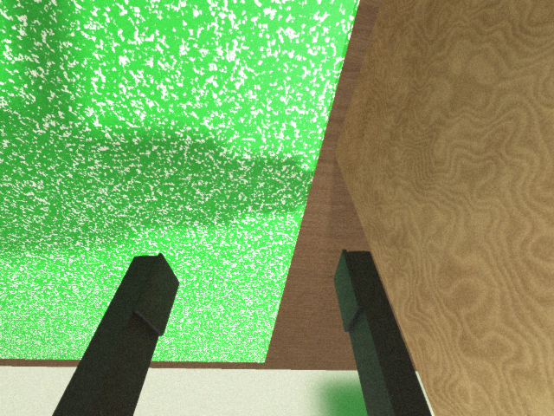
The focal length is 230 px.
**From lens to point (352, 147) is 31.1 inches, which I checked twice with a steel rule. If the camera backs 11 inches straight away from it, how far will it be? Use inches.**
It works out to 42.1 inches.

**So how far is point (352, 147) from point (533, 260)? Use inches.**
23.5 inches

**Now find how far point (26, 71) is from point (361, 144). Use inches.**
Straight line: 29.3 inches.

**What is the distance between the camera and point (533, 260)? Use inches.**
That's 10.1 inches.

